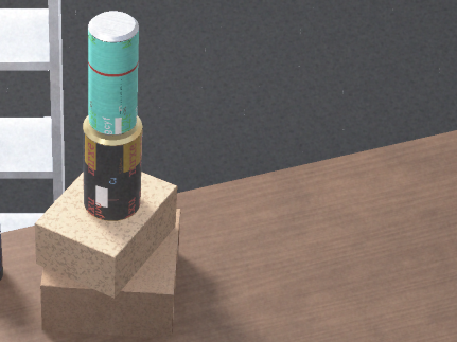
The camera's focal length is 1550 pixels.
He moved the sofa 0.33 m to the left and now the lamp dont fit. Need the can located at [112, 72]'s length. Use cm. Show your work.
Depth ≈ 165.4 cm
Endpoints: (113, 12), (113, 135)
Size in the image = 135 - 12 = 123 px
Actual size = depth · size in the image / focal length = 165.4 · 123 / 1550 = 13.1 cm
